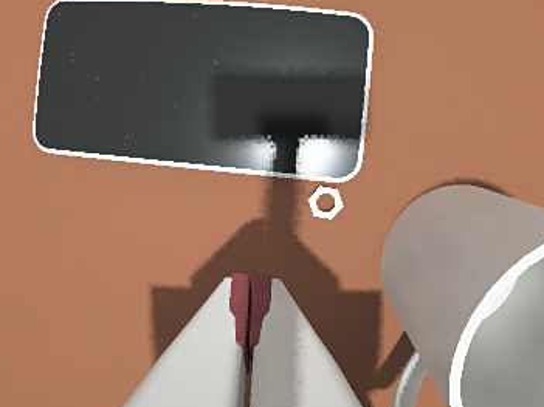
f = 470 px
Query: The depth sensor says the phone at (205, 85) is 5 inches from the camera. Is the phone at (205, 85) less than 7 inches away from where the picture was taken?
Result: Yes
